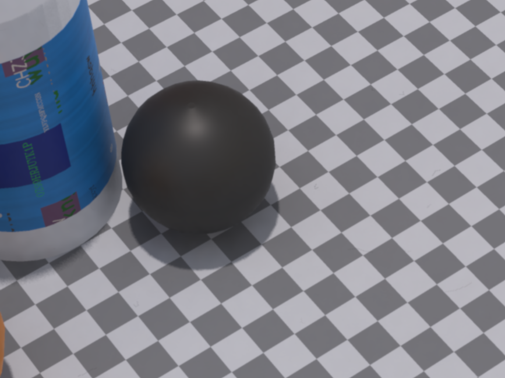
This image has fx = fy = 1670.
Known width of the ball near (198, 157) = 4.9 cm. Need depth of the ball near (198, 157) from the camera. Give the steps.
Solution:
Physical size ≈ 4.9 cm, as given
Endpoints: (124, 136), (272, 178)
Apparent size = sqrt((272 - 124)^2 + (178 - 136)^2) = 154 px
Depth = focal length * physical size / apparent size = 1670 * 4.9 / 154 = 53.1 cm
